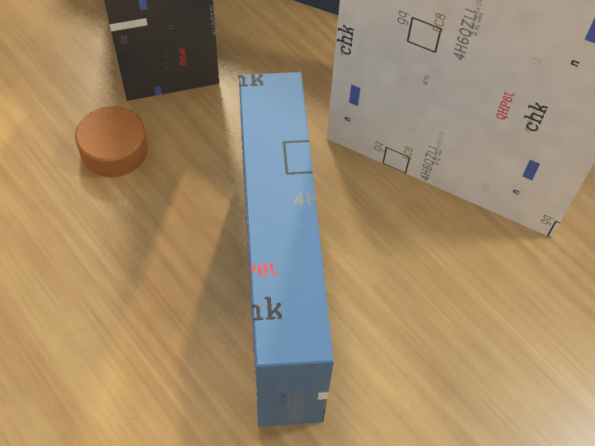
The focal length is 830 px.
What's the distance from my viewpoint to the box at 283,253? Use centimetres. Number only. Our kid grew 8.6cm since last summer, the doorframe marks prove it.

40.6

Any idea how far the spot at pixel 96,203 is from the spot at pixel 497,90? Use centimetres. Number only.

25.2

